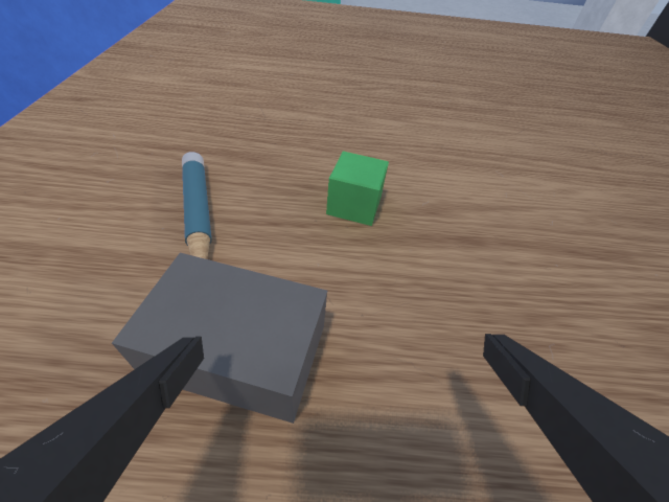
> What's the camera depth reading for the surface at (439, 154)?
around 31.5 cm
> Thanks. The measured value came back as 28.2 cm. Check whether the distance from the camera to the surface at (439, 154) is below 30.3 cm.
yep
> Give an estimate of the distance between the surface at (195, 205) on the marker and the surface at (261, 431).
around 12.7 cm
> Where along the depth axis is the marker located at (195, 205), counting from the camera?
around 20.1 cm
